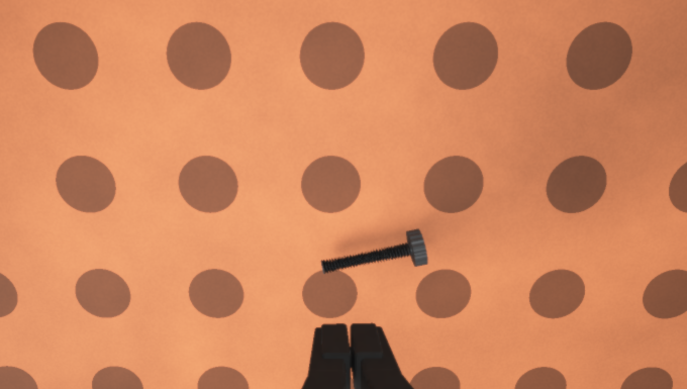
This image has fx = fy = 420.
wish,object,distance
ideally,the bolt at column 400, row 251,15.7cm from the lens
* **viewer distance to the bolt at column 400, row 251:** 14cm
